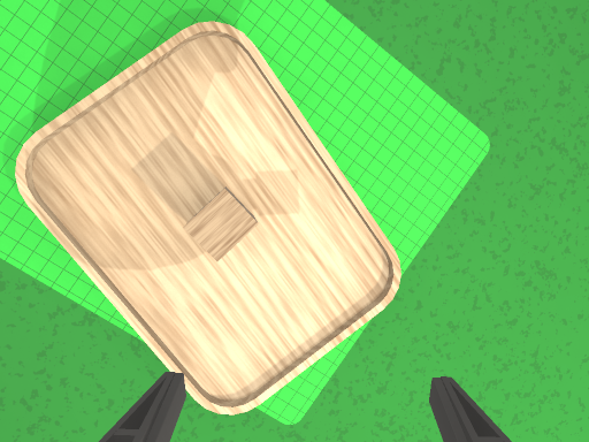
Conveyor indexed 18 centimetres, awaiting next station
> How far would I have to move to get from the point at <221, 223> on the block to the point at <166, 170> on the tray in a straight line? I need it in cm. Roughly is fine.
7 centimetres.
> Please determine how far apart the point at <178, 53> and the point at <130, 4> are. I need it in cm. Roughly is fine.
4 centimetres.
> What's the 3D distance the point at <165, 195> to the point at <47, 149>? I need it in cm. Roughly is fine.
8 centimetres.
